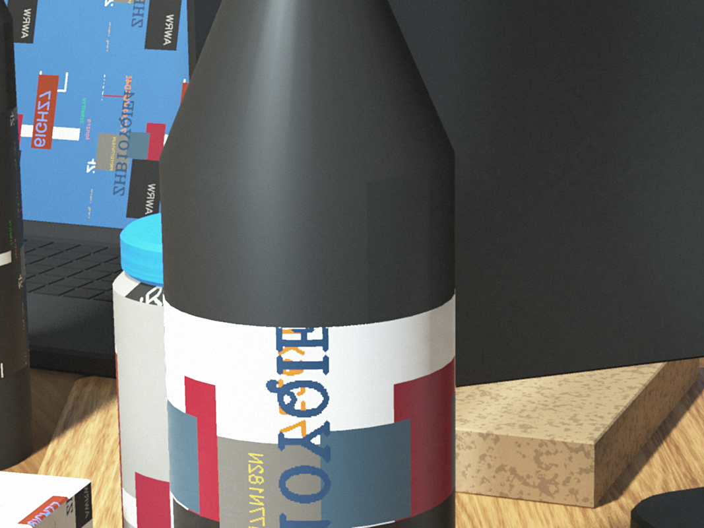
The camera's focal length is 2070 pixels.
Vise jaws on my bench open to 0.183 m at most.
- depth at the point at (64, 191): 1.254 m.
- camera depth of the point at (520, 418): 0.835 m.
